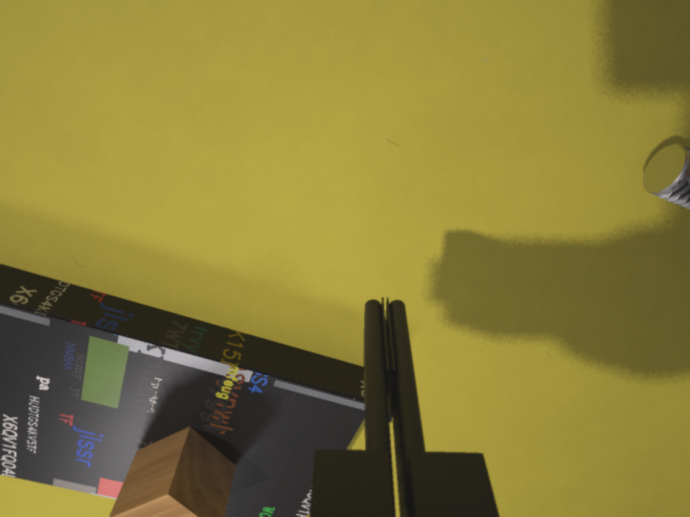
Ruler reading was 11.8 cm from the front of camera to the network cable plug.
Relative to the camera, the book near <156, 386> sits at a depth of 24.7 cm.
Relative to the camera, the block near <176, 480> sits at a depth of 23.9 cm.
